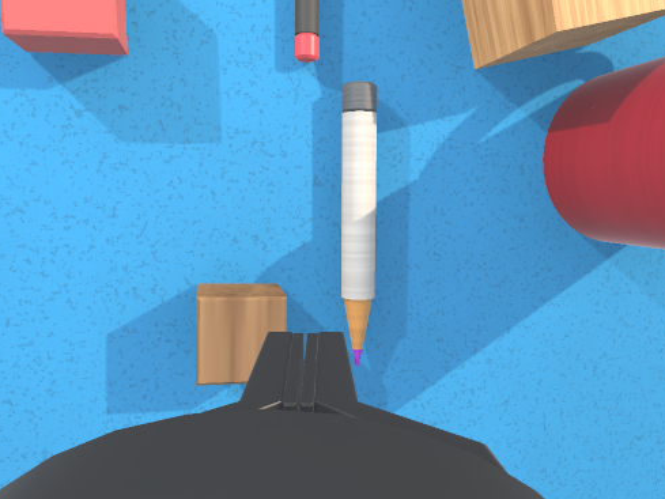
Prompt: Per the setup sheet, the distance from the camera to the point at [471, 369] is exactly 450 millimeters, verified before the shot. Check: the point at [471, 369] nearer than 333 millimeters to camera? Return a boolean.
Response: False

